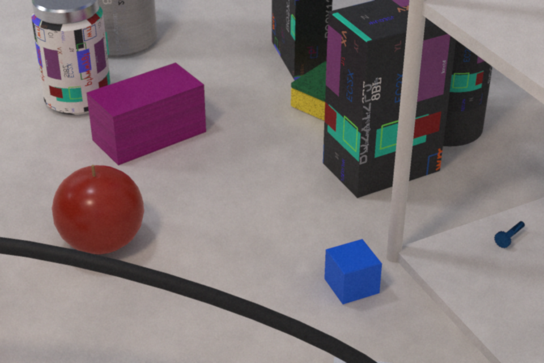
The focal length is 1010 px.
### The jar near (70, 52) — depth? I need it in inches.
38.7

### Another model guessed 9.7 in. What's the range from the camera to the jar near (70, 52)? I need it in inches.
38.7

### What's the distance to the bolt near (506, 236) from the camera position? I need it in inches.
33

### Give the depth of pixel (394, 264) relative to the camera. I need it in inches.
33.3

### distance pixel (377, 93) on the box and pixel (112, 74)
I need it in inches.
14

